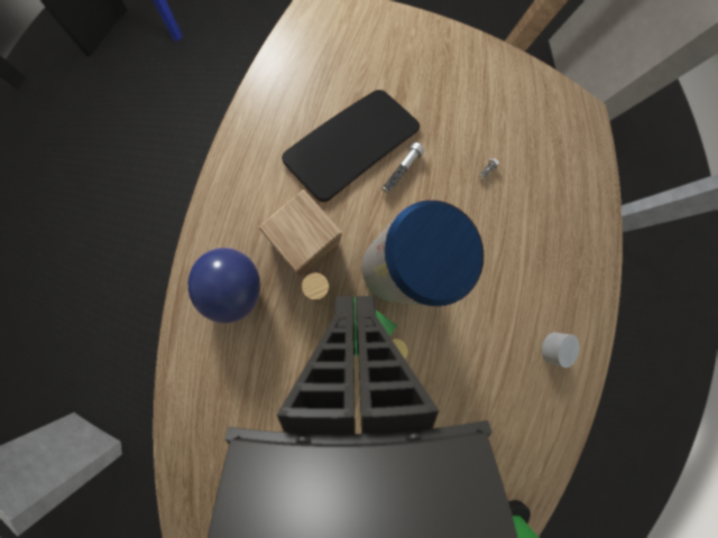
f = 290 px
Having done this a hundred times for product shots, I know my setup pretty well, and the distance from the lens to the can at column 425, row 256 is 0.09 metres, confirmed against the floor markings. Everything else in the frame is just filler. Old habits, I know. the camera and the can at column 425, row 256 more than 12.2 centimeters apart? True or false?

false

